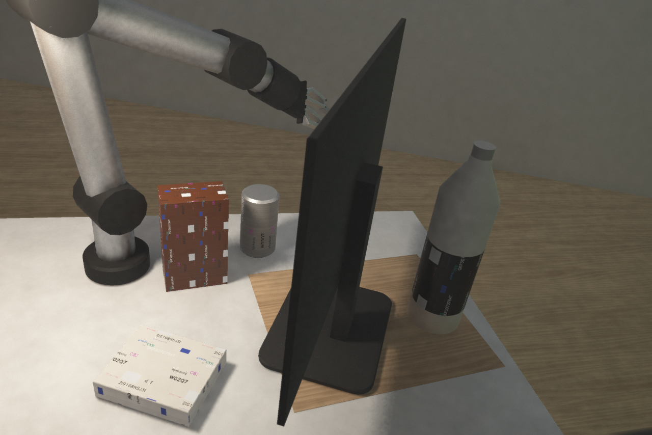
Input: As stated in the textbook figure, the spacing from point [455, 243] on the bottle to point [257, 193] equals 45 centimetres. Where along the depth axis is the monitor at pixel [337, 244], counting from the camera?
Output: approx. 77.9 centimetres
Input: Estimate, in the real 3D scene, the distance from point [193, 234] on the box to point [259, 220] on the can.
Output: approx. 17.1 centimetres
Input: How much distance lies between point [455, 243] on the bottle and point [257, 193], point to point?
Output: 45 centimetres
